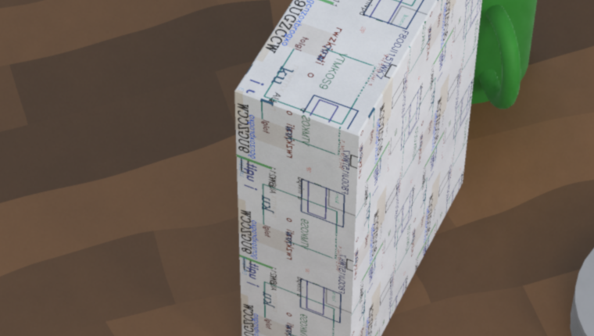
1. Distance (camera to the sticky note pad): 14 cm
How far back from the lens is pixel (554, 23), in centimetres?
about 121 centimetres
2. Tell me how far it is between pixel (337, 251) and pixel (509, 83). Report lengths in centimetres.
about 19.5 centimetres
